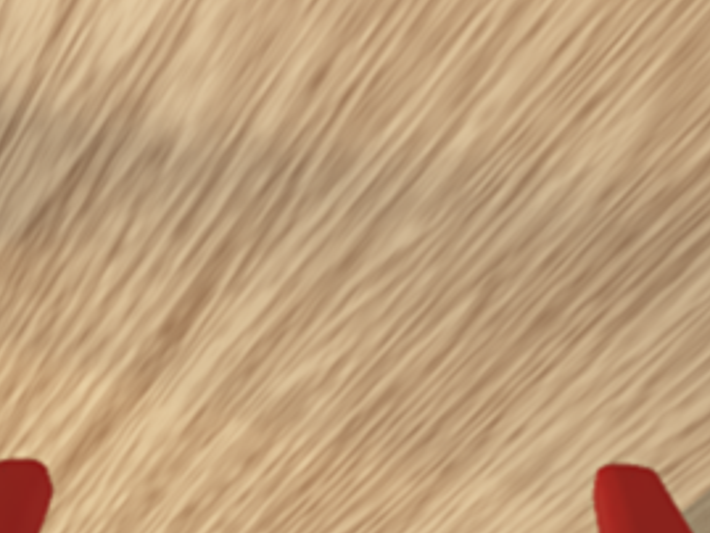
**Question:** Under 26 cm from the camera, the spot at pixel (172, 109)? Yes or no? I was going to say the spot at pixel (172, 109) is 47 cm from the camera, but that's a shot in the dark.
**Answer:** No.

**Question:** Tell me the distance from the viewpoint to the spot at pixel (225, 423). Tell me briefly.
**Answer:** Maybe 42.3 cm.

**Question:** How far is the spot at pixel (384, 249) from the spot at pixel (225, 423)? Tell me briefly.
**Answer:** roughly 11 cm

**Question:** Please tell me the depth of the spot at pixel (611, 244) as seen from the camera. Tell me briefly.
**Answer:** 36.2 cm from the camera.

